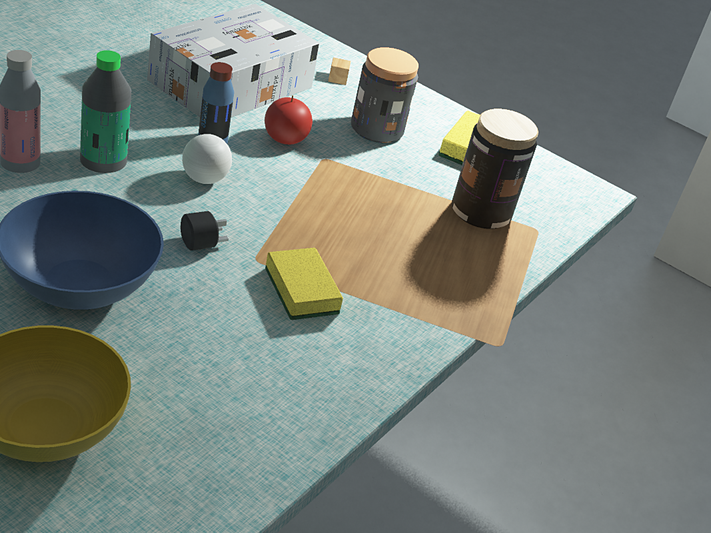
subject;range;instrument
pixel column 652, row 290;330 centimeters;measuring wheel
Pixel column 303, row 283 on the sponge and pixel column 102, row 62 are 48.9 centimeters apart.
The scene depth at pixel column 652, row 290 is 330 centimeters.
